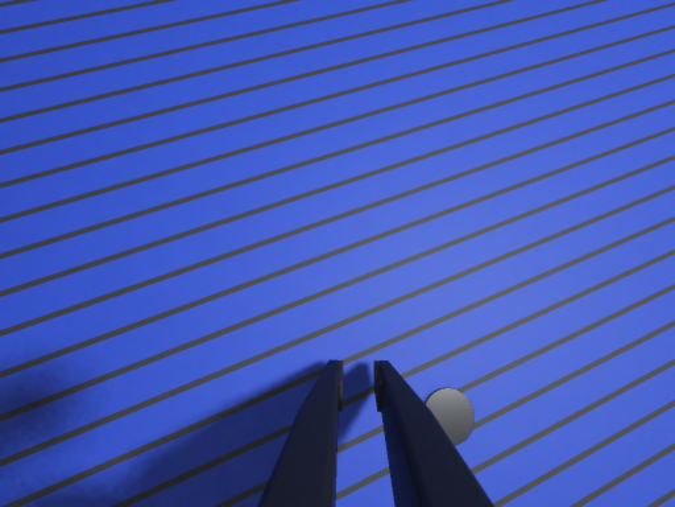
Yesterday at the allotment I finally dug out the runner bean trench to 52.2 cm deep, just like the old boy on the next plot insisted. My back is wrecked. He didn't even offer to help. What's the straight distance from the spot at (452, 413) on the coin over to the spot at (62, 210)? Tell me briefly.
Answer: That's roughly 21.1 cm.
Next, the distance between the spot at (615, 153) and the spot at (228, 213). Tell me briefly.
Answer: 23.4 cm or so.
